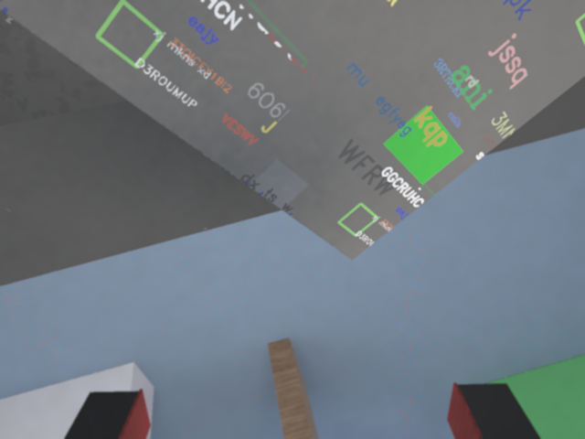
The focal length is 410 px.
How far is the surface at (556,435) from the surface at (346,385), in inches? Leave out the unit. 36.4
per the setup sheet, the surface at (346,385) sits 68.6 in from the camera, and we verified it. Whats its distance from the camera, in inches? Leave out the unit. 68.6
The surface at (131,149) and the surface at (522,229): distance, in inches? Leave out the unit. 54.1
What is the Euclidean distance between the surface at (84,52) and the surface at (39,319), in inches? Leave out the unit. 49.5
